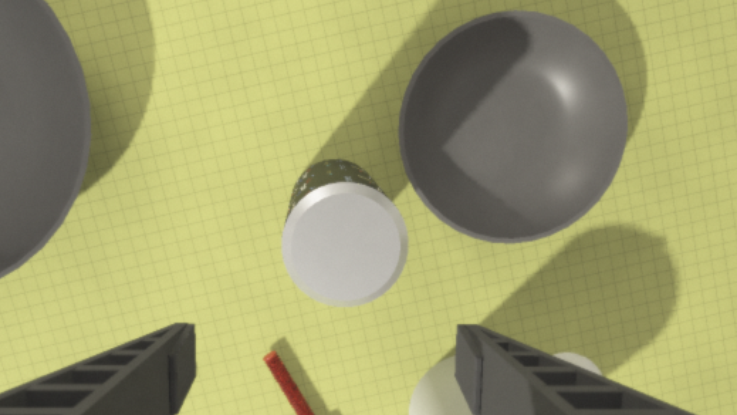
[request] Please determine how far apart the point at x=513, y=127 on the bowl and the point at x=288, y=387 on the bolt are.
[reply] 207 millimeters
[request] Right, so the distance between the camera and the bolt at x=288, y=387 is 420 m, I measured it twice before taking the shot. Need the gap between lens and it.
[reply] It looks closer to 415 millimeters, so I'd double-check that 420 m.
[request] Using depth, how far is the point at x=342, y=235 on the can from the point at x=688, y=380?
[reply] 291 millimeters
